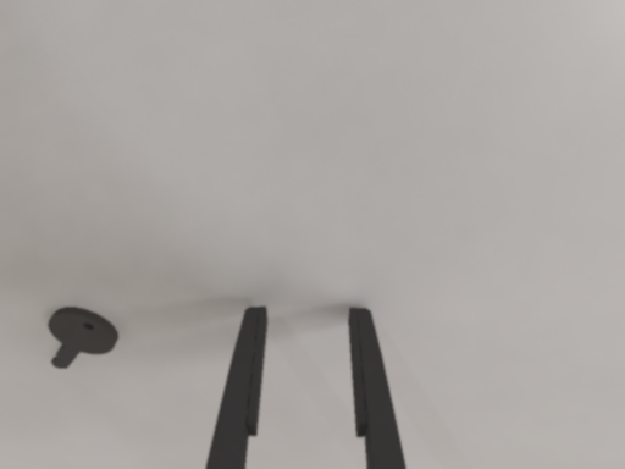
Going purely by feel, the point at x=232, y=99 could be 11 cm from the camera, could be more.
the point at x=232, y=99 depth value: 10 cm
